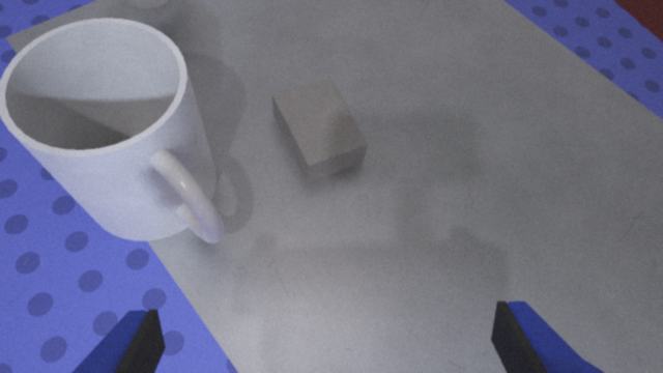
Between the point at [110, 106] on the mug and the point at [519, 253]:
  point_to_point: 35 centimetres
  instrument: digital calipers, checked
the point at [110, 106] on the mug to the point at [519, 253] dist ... 35 centimetres
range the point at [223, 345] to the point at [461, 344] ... 17 centimetres
